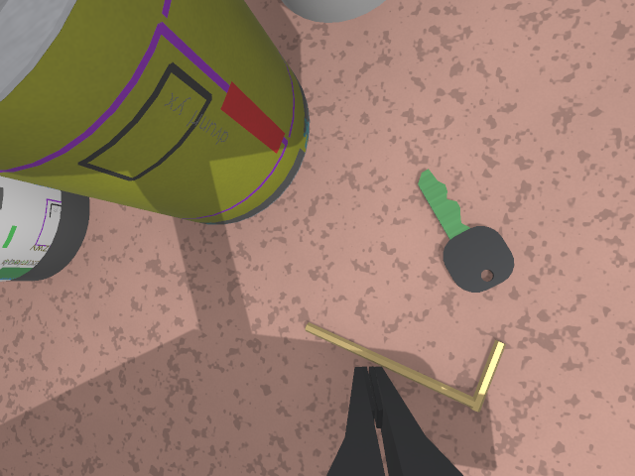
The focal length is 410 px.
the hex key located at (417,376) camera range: 139 millimeters.
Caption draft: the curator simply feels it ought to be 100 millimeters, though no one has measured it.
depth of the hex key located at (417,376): 139 millimeters.
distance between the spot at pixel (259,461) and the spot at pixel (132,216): 112 millimeters.
